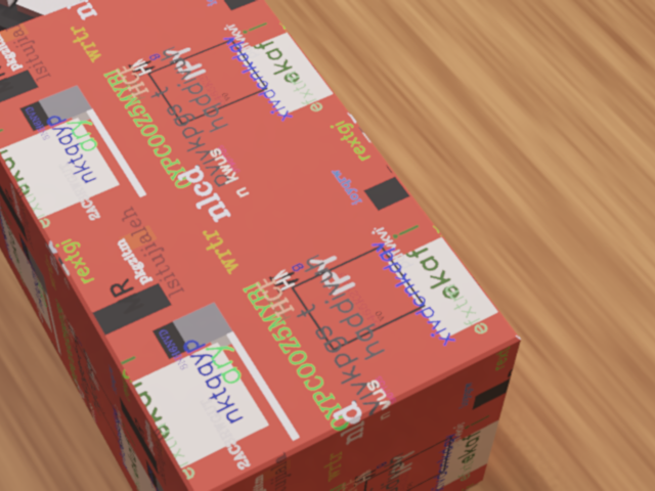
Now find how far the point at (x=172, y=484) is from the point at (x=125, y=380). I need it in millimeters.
about 24 millimeters

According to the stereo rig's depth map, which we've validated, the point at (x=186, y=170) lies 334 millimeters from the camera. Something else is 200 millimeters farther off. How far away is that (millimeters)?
534 millimeters

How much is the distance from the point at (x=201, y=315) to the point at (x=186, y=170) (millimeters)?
about 39 millimeters

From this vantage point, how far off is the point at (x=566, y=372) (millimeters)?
about 387 millimeters

